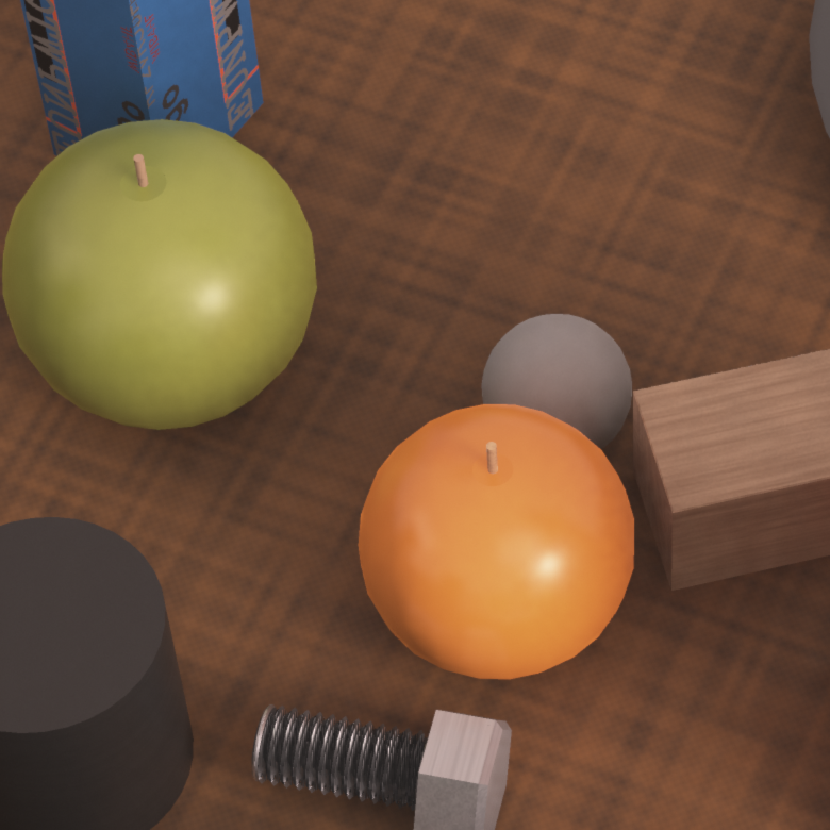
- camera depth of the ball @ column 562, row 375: 0.875 m.
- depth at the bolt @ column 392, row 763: 0.827 m.
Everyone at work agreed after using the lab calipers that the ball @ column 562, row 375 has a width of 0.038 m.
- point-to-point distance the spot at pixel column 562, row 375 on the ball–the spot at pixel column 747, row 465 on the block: 0.055 m.
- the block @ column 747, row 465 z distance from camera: 0.858 m.
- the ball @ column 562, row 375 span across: 0.038 m.
